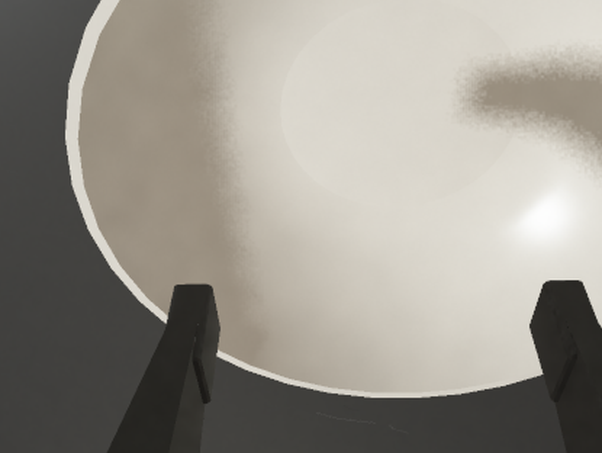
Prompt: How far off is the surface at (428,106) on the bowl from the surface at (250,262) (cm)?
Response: around 7.7cm

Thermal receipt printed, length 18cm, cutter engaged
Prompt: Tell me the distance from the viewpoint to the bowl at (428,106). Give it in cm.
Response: around 19.7cm

